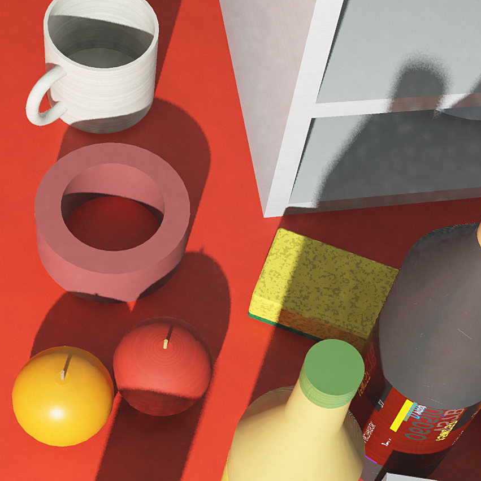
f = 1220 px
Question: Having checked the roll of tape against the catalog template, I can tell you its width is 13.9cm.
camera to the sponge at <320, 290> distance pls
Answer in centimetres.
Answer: 115.8 cm

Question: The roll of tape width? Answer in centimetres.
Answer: 13.9 cm

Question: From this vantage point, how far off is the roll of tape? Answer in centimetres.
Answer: 119.1 cm

